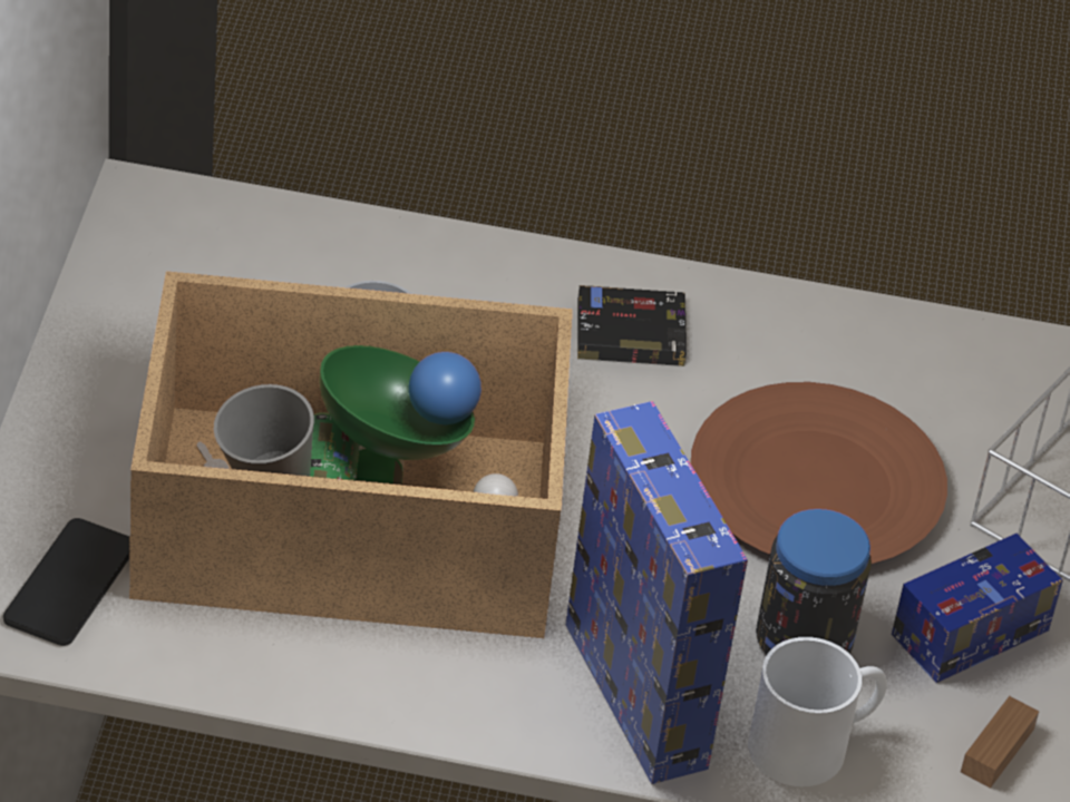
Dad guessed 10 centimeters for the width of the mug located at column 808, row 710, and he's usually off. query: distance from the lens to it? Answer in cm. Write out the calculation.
Real size ≈ 9.1 cm
Endpoints: (759, 687), (848, 736)
Size in the image = √((848 − 759)² + (736 − 687)²) = 102 px
Focal length ≈ 3590 px
Depth = focal length × real size / size in the image = 3590 × 9.1 / 102 = 320.3 cm
